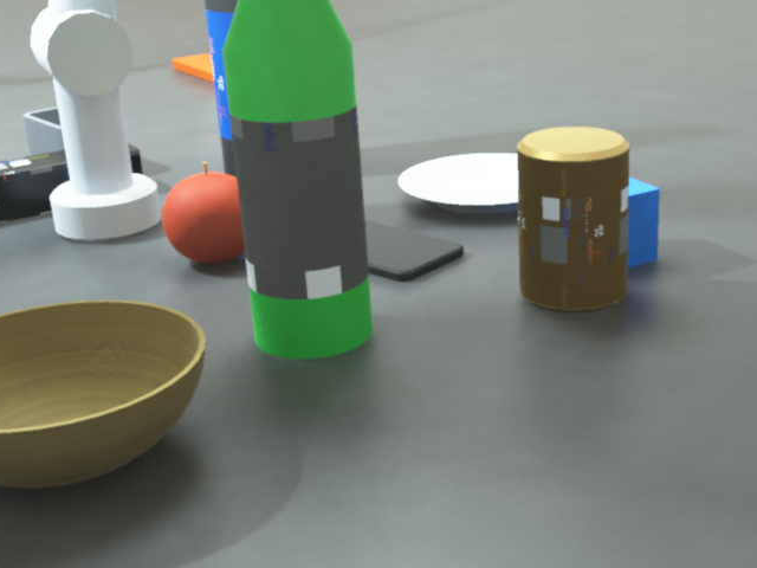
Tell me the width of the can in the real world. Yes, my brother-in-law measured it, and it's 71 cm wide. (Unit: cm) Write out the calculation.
71 cm can't be right, so I'll go by the picture.
Distance from the camera: about 77.3 cm
Endpoints: (518, 220), (627, 220)
Apparent size = 627 - 518 = 109 px
Focal length: about 1170 px
Real size = distance from the camera * apparent size / focal length = 77.3 * 109 / 1170 = 7.2 cm
